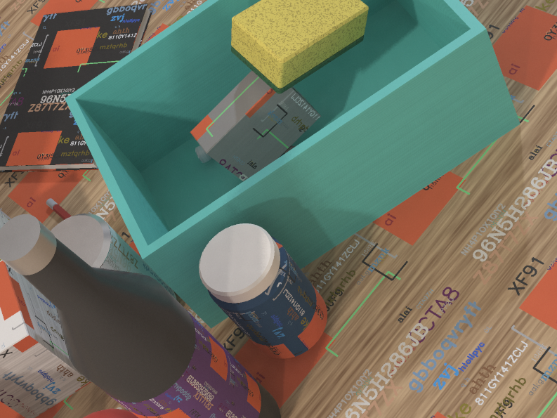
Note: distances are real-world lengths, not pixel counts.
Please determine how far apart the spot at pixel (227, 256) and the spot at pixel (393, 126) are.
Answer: 0.16 m
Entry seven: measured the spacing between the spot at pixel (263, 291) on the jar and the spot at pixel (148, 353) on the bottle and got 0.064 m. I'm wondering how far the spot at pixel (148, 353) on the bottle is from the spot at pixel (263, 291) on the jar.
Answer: According to the information above, 0.064 m.
